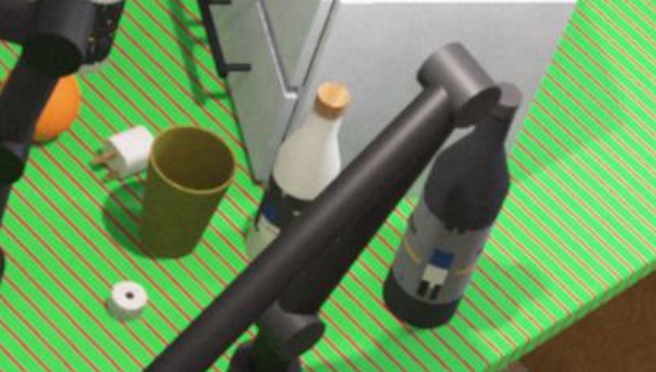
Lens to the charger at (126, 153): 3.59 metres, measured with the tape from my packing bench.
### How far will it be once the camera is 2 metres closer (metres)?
1.59 metres

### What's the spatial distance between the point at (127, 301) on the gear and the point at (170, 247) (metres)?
roughly 0.08 metres

